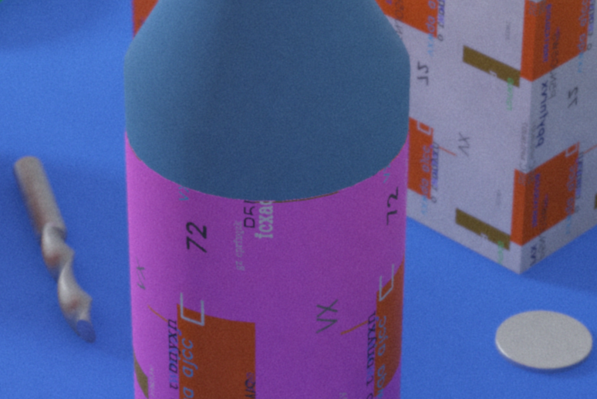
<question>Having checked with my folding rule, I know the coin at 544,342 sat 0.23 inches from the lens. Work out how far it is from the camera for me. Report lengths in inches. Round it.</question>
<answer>About 25 inches, going by the photo. Is 0.23 inches a typo?</answer>
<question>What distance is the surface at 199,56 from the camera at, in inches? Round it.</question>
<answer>21 inches</answer>
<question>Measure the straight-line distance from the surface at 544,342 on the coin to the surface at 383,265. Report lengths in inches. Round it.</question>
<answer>4 inches</answer>
